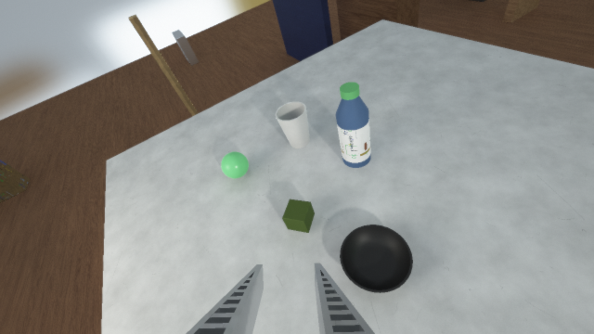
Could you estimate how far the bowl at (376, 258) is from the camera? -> I'd estimate 37 cm.
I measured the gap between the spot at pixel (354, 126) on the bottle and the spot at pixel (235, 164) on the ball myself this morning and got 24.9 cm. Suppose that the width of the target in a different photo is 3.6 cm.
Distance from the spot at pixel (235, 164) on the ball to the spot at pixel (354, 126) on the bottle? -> 24.9 cm
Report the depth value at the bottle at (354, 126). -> 42.8 cm.
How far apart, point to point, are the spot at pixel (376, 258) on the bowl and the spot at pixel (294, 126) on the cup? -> Straight line: 29 cm.
